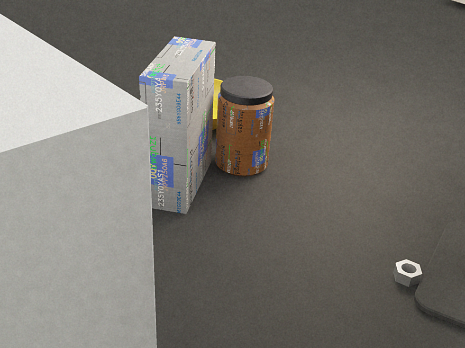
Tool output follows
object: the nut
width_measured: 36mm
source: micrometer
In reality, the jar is 88mm wide.
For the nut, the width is 36mm.
